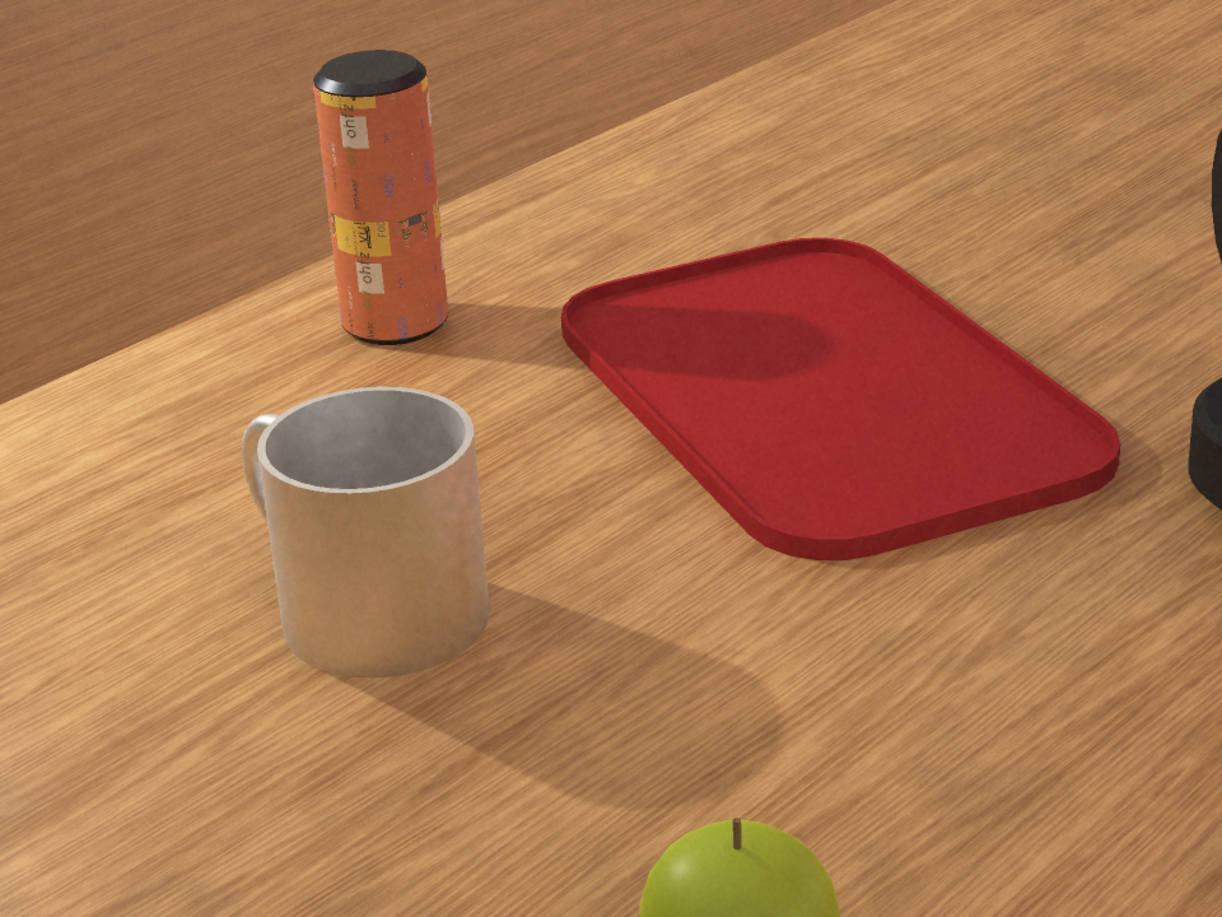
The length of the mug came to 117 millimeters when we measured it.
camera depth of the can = 1088 millimeters
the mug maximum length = 117 millimeters
